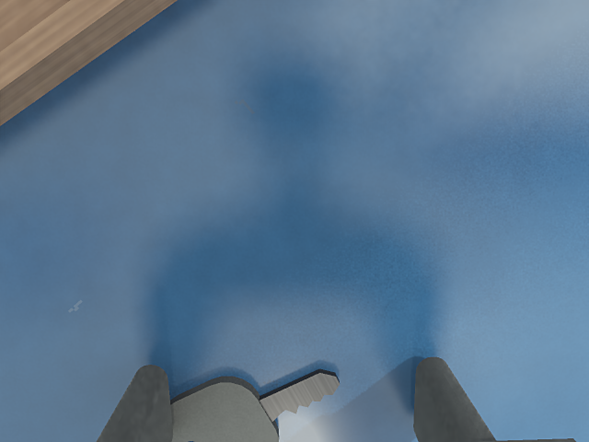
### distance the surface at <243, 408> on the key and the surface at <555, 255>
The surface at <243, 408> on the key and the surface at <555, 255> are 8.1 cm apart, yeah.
8.1 cm

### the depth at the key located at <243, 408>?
10.9 cm

